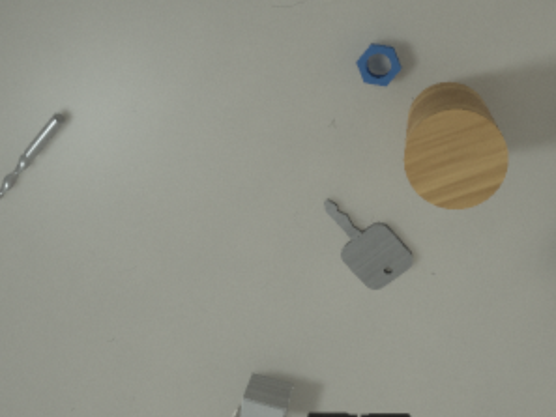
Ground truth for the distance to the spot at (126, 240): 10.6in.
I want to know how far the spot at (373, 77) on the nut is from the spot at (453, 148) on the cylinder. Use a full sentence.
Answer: The vector from the spot at (373, 77) on the nut to the spot at (453, 148) on the cylinder has a length of 2.1in.
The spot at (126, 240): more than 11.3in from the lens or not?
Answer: No.
